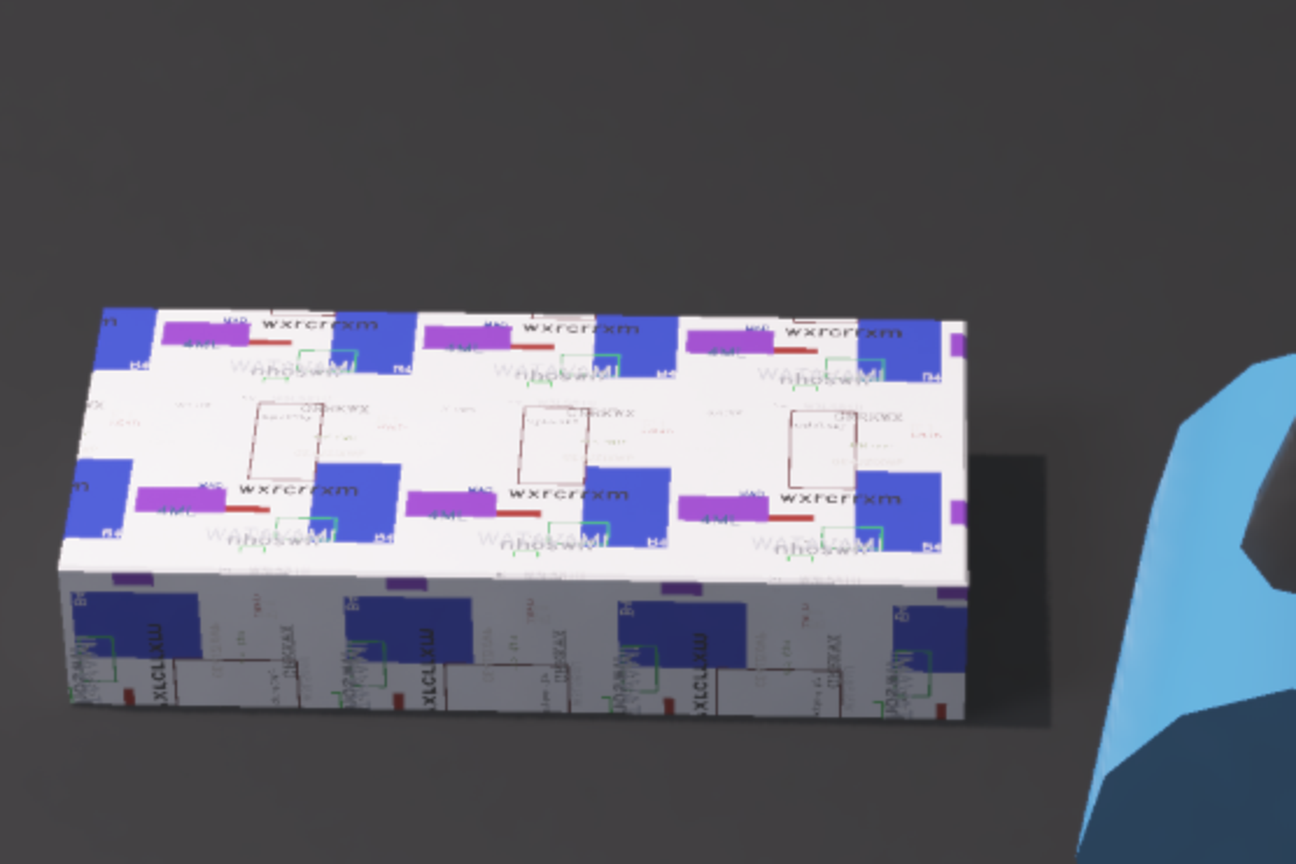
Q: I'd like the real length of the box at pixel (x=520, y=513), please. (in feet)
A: 0.6 ft
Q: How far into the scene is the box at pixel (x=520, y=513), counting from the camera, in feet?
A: 3.9 ft
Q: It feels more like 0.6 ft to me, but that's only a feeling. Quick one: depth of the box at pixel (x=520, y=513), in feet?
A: 3.9 ft
